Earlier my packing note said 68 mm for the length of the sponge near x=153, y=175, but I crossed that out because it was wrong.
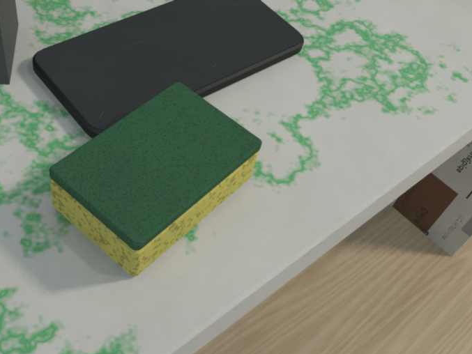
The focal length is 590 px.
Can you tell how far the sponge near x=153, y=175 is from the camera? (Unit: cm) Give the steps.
Actual size: about 9.2 cm
Edges: (82, 231), (220, 111)
Size in pixels = sqrt((220 - 82)^2 + (231 - 111)^2) = 183 px
Depth = focal length * actual size / size in pixels = 590 * 9.2 / 183 = 29.7 cm
